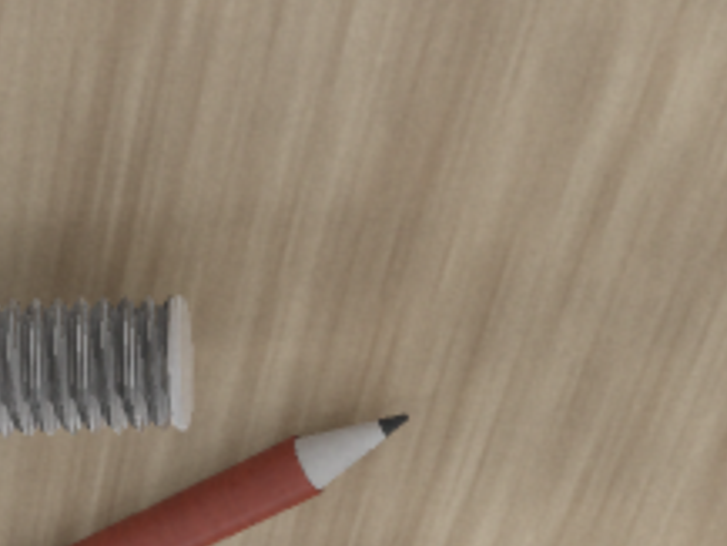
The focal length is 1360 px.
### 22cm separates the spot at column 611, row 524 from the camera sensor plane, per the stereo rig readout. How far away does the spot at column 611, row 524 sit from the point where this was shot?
22cm

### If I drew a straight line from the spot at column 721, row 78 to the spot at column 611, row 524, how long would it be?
Around 7.2cm

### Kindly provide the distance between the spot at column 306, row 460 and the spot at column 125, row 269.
Around 4cm

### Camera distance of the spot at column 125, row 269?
Around 20cm

